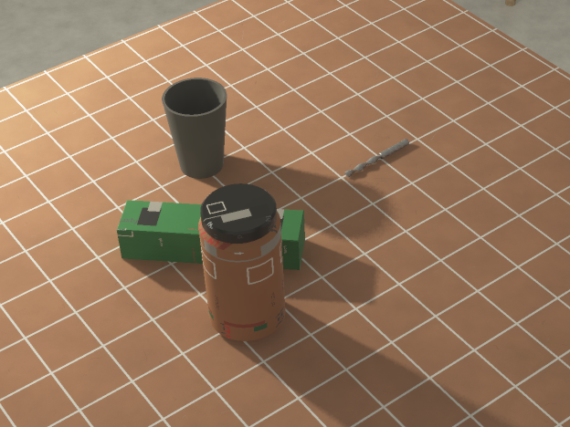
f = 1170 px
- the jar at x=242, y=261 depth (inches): 42
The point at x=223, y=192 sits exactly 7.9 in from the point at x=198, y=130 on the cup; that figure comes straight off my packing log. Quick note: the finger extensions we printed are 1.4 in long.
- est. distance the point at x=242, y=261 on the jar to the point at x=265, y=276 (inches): 1.4
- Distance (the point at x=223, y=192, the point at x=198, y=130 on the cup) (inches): 7.9
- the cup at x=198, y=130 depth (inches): 49.9
